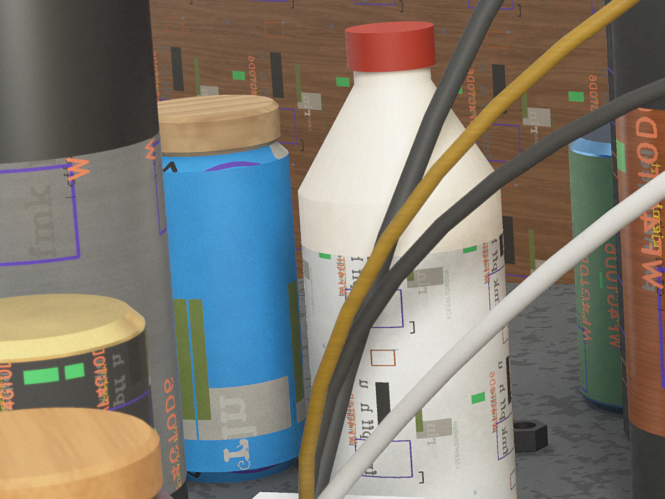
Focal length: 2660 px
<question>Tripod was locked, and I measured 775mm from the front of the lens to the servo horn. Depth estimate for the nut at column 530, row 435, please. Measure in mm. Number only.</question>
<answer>1018</answer>
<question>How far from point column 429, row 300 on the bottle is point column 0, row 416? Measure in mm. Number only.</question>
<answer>229</answer>
